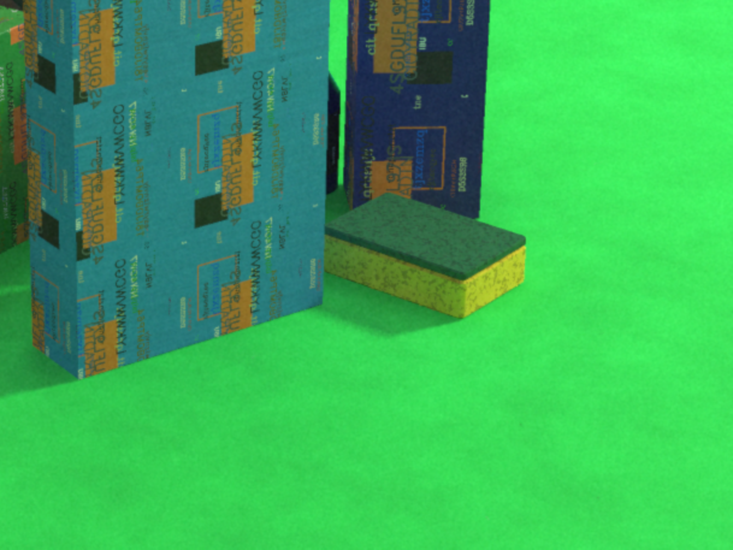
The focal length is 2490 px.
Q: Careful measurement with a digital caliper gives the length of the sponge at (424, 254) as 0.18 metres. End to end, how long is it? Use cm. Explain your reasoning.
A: Actual span ≈ 18.0 cm, as given
So the length is 18.0 cm.
